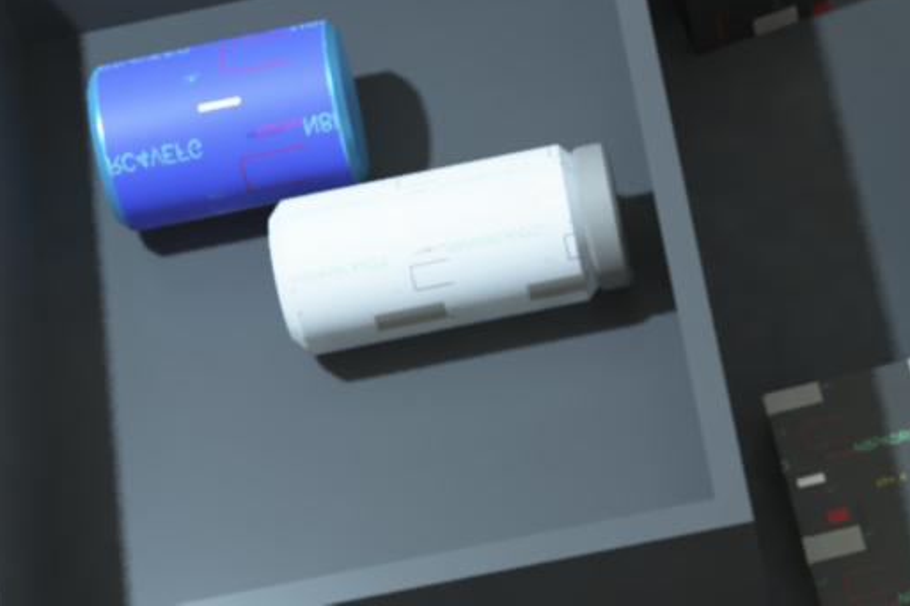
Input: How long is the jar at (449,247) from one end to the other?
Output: around 0.15 metres
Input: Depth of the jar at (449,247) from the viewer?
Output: around 1.42 metres
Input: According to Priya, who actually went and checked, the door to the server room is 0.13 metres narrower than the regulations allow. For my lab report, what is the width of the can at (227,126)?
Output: around 0.07 metres
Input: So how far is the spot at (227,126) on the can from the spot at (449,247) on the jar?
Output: around 0.12 metres
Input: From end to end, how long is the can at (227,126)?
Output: around 0.12 metres
